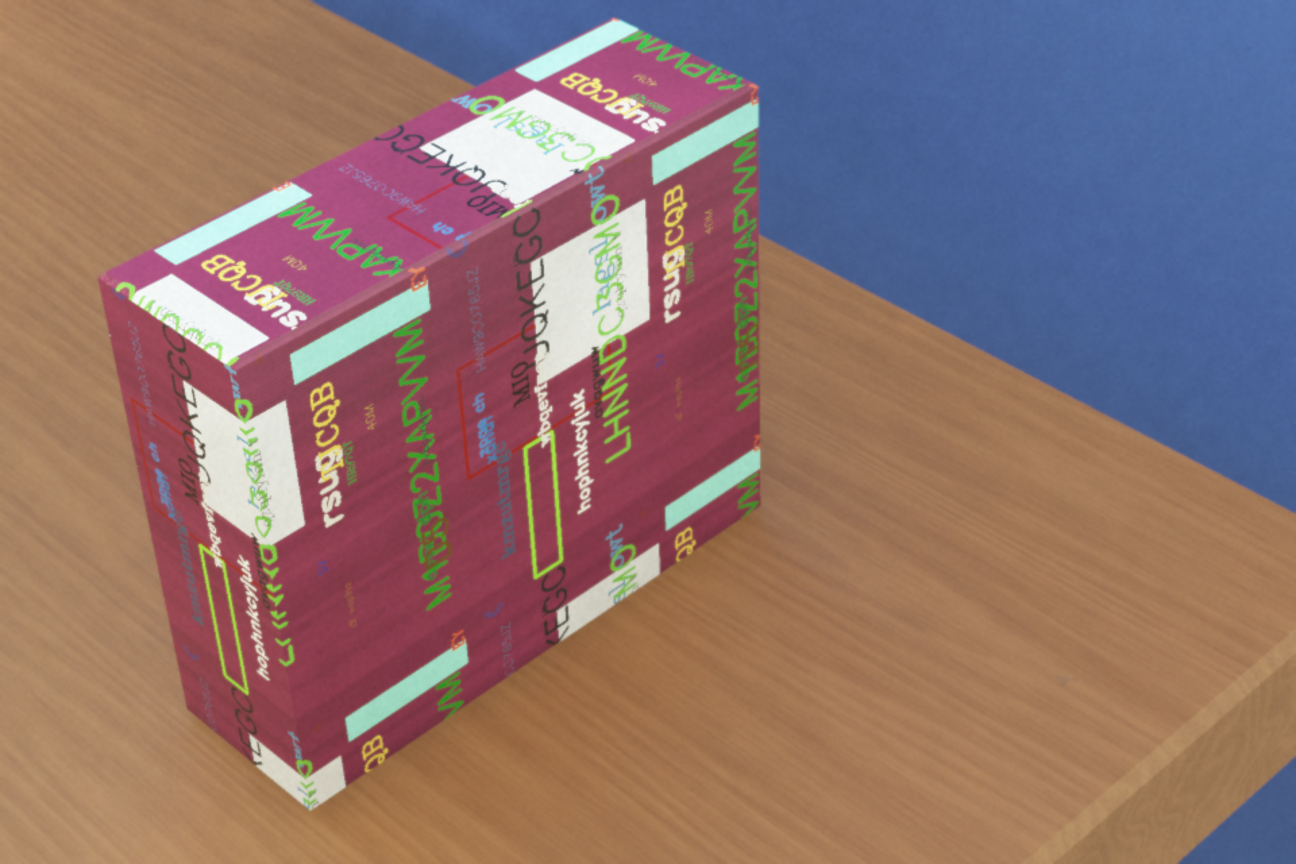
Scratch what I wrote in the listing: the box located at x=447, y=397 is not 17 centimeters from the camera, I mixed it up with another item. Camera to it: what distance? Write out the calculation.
True span: about 9.5 cm
Edges: (158, 566), (758, 266)
Apparent span = sqrt((758 - 158)^2 + (566 - 266)^2) = 671 px
Focal length: about 2450 px
Distance from the camera = focal length * true span / apparent span = 2450 * 9.5 / 671 = 34.7 cm
